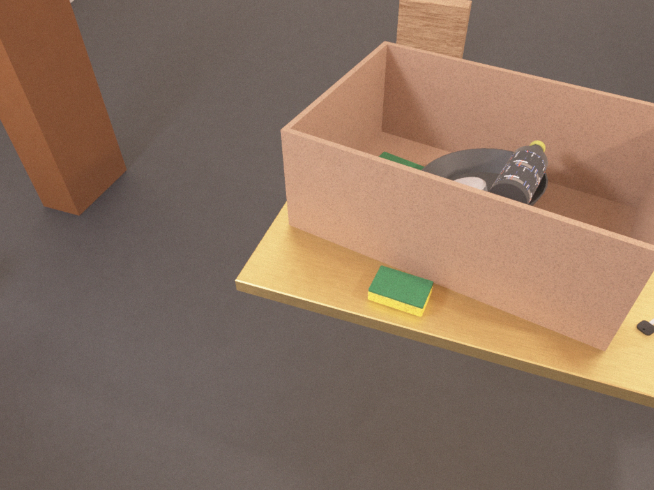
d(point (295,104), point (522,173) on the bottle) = 189.3 centimetres.
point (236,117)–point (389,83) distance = 149.2 centimetres.
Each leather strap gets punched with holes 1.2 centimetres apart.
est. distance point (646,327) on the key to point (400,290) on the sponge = 40.3 centimetres.
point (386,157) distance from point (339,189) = 28.3 centimetres.
